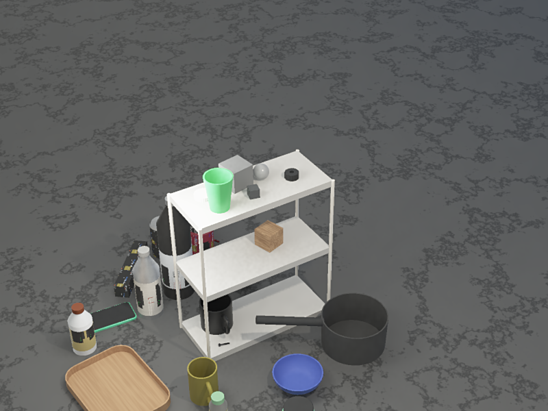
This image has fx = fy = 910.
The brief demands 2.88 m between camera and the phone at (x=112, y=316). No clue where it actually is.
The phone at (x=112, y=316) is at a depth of 2.41 m.
